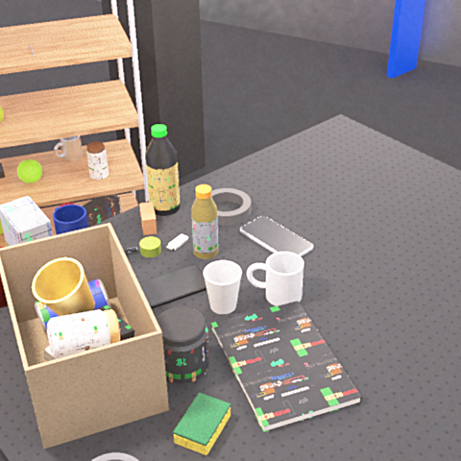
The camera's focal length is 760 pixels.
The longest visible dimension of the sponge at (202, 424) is 3.5 inches.
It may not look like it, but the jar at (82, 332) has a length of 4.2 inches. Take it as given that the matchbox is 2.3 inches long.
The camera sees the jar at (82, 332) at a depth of 45.7 inches.
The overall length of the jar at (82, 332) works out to 4.2 inches.
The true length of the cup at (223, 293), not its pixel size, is 3.9 inches.
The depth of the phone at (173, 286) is 59.4 inches.
